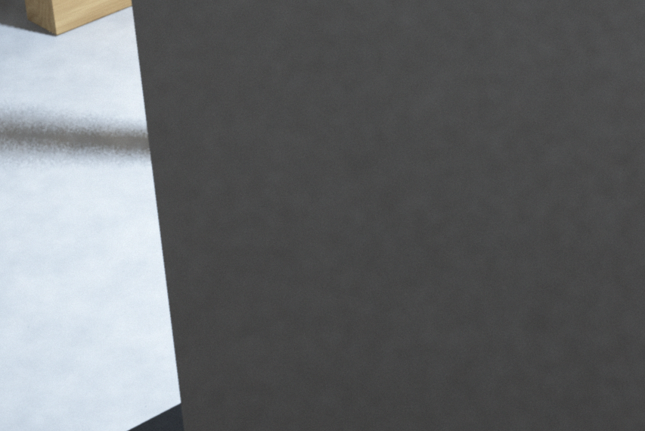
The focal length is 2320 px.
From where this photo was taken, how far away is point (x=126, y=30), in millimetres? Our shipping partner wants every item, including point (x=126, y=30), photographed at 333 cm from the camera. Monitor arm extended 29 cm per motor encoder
3638 mm
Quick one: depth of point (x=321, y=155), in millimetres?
1174 mm
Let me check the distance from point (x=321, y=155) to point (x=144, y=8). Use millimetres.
120 mm
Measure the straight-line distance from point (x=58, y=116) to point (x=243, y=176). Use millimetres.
2255 mm
